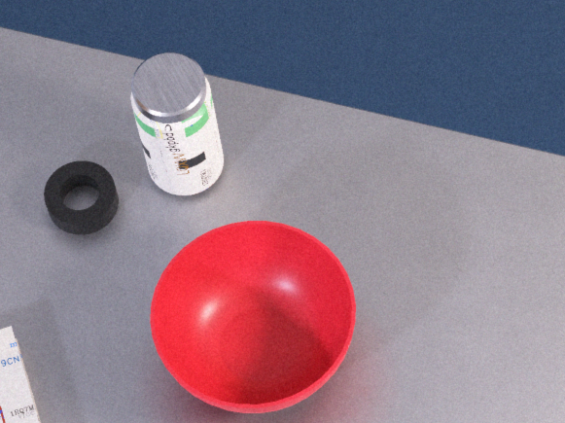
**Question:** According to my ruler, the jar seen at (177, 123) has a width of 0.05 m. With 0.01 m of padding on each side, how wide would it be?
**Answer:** 0.07 m

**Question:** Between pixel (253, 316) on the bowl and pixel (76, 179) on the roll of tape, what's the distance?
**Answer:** About 0.16 m

